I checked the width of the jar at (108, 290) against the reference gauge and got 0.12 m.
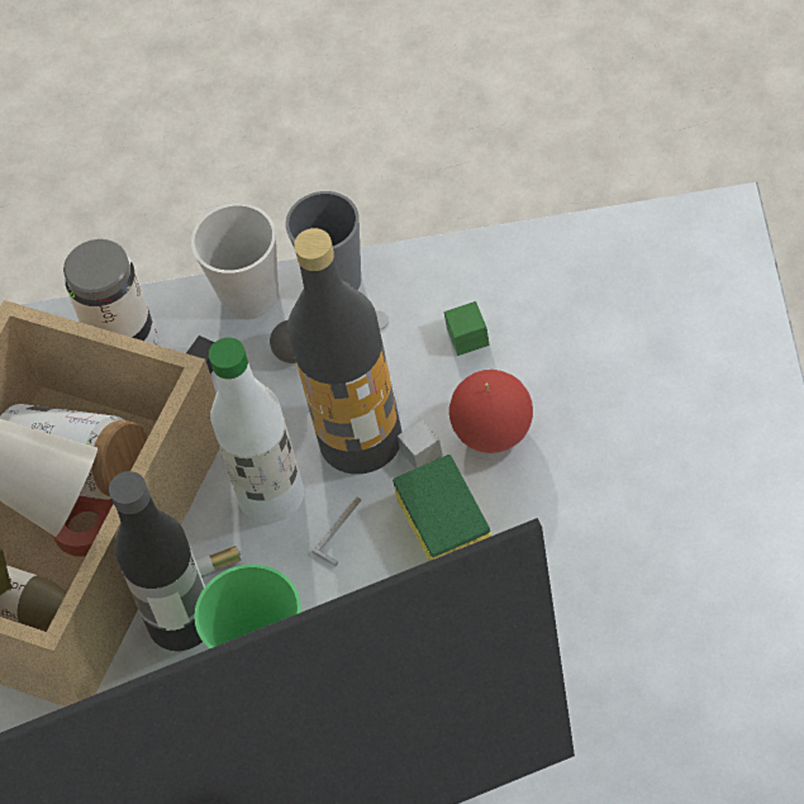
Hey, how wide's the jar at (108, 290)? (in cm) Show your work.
Physical span: about 12.0 cm (given)
No estimate is needed, so the answer is 12.0 cm.
